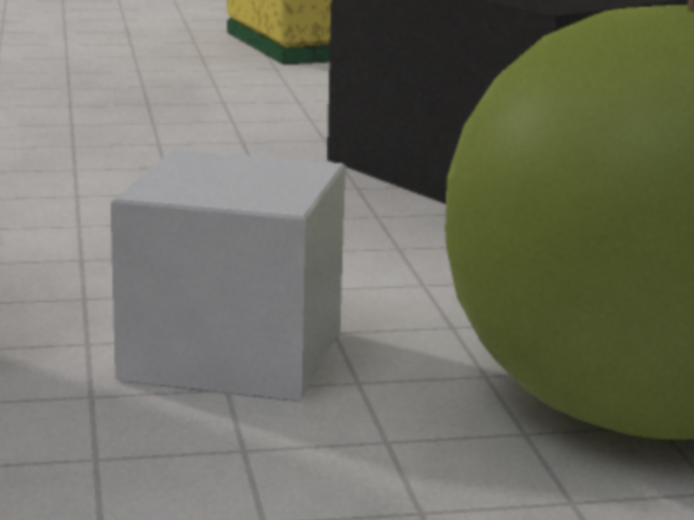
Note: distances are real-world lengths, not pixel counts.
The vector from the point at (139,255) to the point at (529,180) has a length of 7 centimeters.
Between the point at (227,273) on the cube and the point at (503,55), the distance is 11 centimeters.
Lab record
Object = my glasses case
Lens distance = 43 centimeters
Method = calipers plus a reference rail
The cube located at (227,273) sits 24 centimeters from the camera.
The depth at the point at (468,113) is 34 centimeters.
